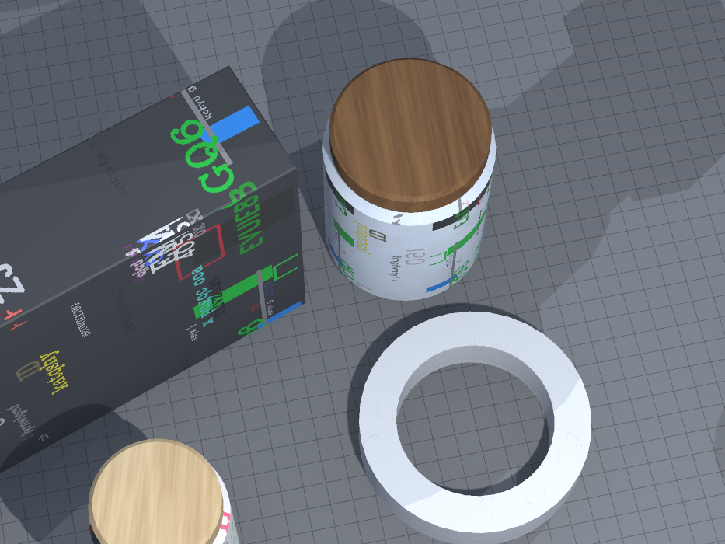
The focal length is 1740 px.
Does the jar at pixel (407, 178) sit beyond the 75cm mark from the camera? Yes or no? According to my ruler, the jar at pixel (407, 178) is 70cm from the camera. no
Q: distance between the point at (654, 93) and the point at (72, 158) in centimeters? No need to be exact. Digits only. 31
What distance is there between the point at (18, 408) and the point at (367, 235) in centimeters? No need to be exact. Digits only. 16
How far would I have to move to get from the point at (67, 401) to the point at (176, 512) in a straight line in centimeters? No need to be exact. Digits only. 11
